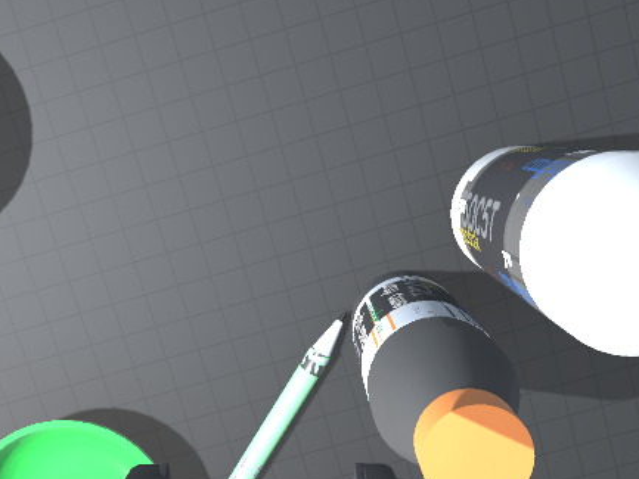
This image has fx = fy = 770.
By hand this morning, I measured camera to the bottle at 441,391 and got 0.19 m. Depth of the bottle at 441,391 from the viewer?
Measured from the camera, the bottle at 441,391 is 0.19 m away.

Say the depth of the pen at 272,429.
The depth of the pen at 272,429 is 0.302 m.

